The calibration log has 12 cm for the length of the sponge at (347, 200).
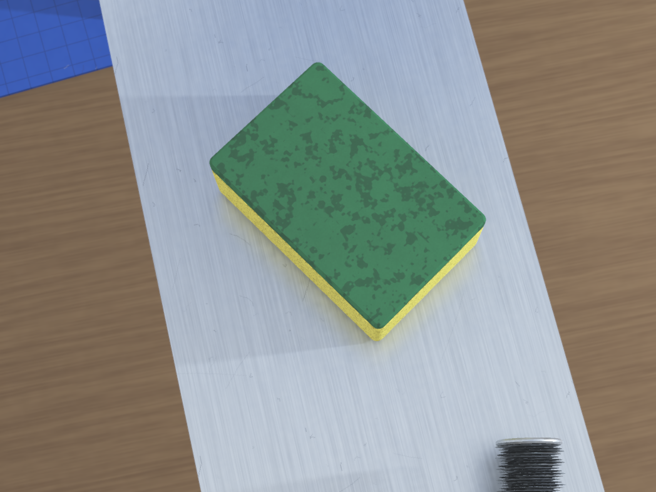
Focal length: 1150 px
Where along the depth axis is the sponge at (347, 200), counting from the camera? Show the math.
Real size = 12.0 cm (from the question)
Edge pixels: (260, 113), (435, 284)
Size in pixels = √((435 - 260)² + (284 - 113)²) = 245 px
Distance = focal length · real size / size in pixels = 1150 · 12.0 / 245 = 56.3 cm
